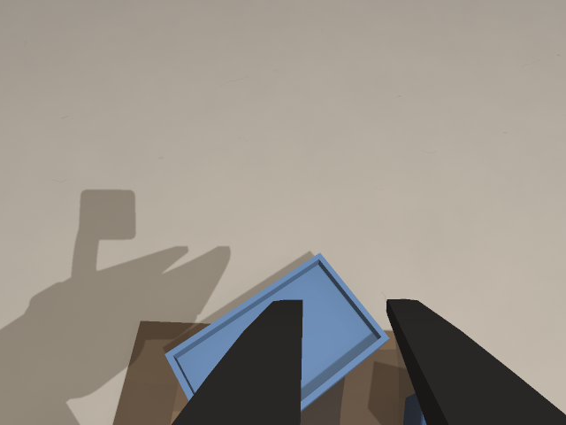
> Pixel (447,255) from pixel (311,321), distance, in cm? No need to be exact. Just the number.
12
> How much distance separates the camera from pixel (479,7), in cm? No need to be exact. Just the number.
48
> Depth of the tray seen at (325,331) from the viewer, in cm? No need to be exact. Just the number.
27
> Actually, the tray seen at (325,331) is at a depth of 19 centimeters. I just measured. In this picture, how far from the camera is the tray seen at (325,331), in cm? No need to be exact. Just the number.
19
